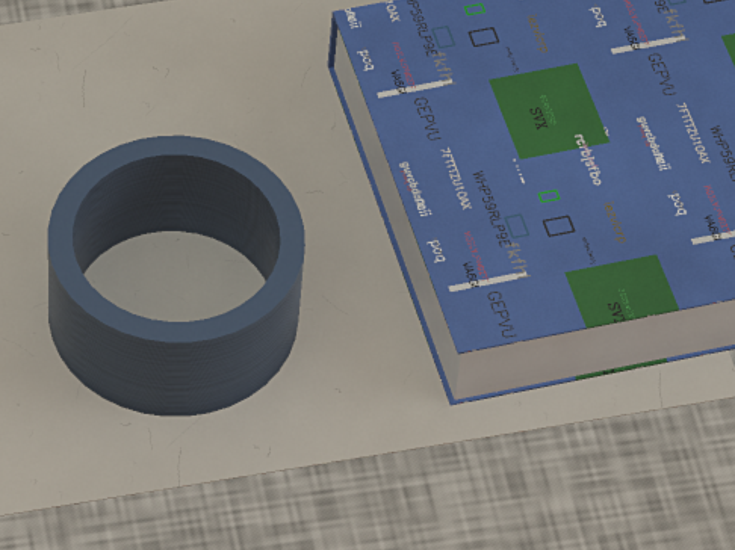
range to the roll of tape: 1.38m.
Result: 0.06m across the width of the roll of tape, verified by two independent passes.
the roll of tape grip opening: 0.06m.
